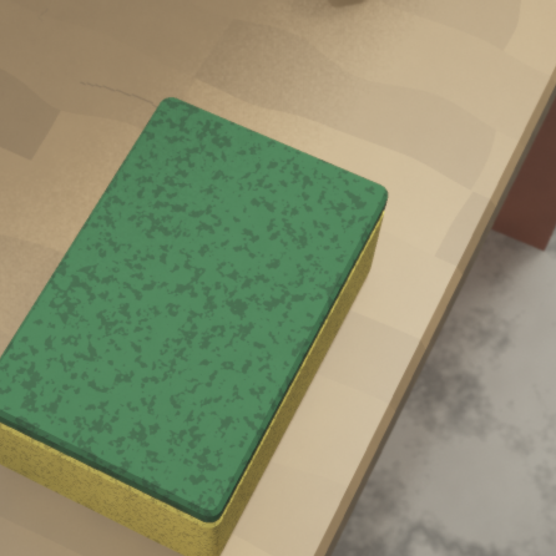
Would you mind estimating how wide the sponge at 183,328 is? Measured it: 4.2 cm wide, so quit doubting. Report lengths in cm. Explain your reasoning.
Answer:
True size ≈ 4.2 cm (given)
So the width is 4.2 cm.
